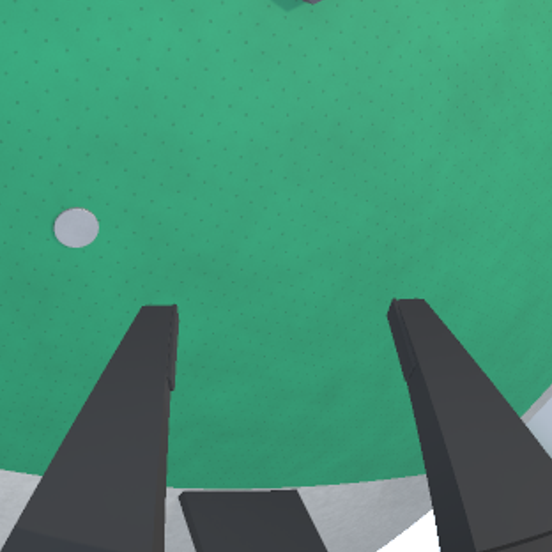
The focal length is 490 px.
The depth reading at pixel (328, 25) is 22.6 cm.
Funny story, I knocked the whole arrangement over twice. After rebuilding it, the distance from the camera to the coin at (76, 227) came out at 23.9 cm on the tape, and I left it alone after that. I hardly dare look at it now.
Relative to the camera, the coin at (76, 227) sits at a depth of 23.9 cm.
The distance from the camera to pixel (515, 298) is 48.4 cm.
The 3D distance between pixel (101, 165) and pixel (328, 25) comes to 13.7 cm.
